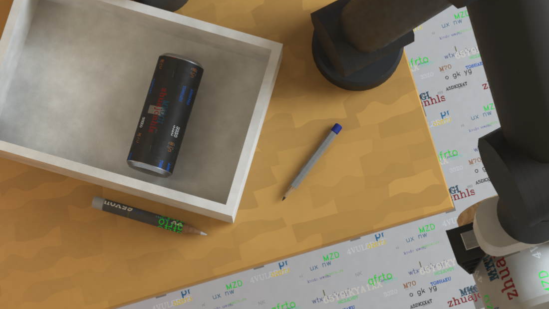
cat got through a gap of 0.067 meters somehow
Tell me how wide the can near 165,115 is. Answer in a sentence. The physical width of the can near 165,115 comes out to 0.05 meters.
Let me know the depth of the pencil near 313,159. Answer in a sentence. The depth at the pencil near 313,159 is 1.62 meters.
